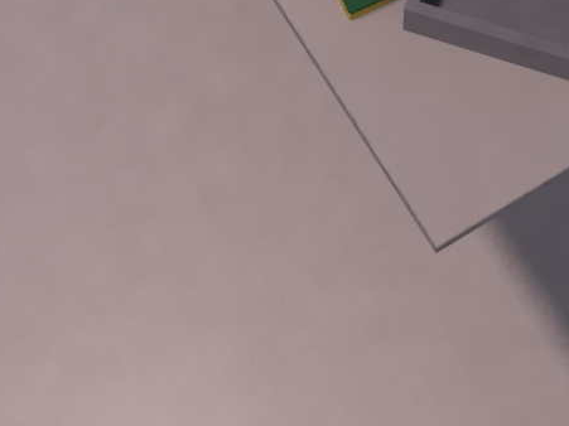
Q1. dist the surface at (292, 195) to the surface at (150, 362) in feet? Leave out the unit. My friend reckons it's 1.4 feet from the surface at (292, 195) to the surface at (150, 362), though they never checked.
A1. 1.1

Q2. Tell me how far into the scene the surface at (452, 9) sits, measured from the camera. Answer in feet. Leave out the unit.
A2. 9.3

